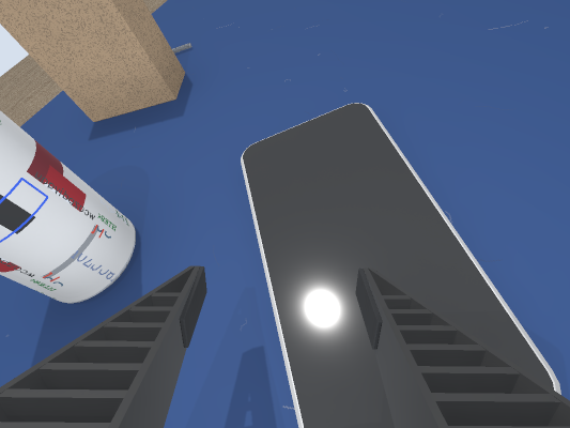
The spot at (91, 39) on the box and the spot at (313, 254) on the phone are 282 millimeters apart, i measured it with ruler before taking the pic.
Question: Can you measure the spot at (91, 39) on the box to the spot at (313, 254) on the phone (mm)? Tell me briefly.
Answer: Straight line: 282 millimeters.

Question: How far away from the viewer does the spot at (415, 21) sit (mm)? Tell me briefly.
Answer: The depth is 301 millimeters.

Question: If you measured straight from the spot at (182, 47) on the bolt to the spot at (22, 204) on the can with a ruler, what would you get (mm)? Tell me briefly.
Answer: 306 millimeters

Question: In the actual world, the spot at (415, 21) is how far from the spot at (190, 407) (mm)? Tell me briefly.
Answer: I get 337 millimeters.

